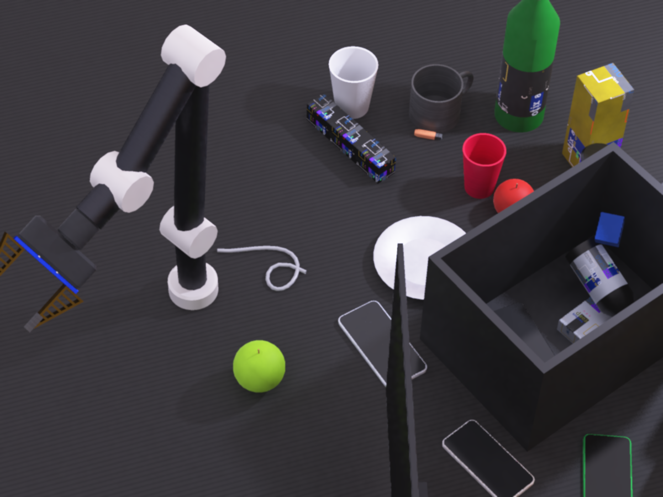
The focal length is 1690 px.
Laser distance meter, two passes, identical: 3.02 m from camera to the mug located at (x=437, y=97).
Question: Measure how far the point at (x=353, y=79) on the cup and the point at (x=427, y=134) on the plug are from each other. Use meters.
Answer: 0.17

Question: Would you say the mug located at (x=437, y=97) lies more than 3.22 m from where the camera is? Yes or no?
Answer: no

